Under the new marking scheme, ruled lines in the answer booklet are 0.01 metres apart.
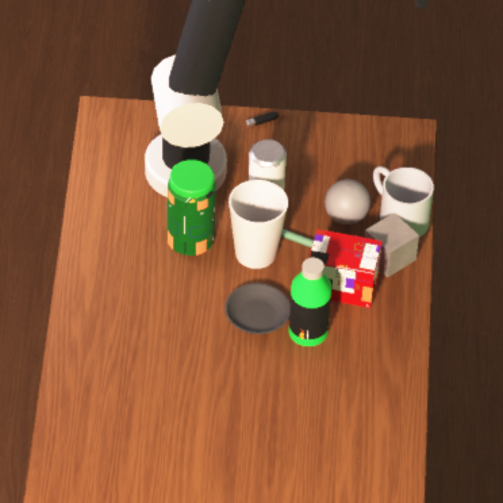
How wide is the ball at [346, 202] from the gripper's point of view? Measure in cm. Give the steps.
Depth ≈ 424.7 cm
Endpoints: (325, 202), (369, 202)
Apparent size = 369 - 325 = 44 px
Focal length ≈ 2910 px
True size = depth * apparent size / focal length = 424.7 * 44 / 2910 = 6.4 cm
